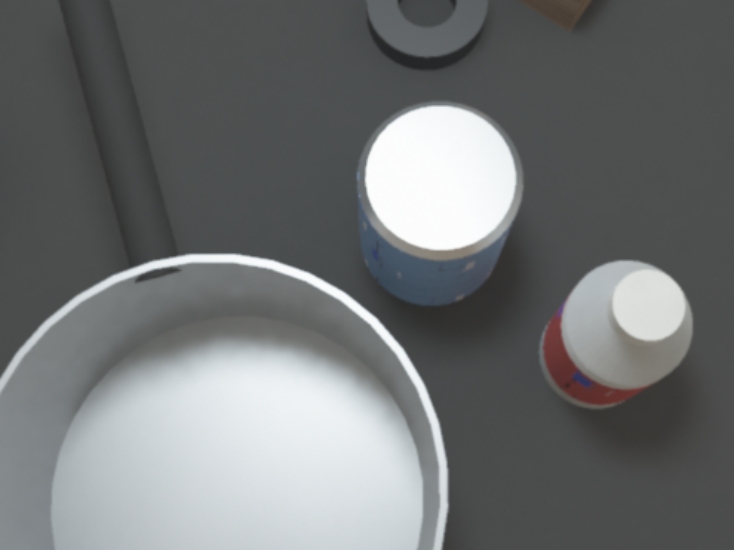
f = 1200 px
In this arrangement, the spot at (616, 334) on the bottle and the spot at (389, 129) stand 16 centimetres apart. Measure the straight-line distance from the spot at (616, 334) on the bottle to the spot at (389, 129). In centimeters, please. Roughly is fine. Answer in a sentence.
The vector from the spot at (616, 334) on the bottle to the spot at (389, 129) has a length of 16 centimetres.
